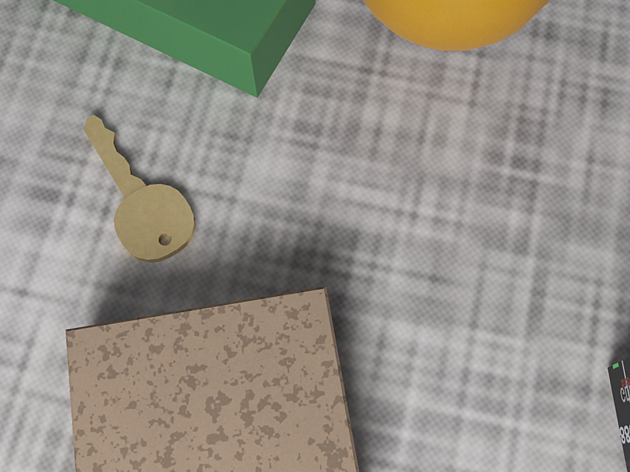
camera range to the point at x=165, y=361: 21 cm.
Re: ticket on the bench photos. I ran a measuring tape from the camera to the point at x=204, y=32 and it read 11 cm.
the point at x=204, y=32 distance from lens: 11 cm.
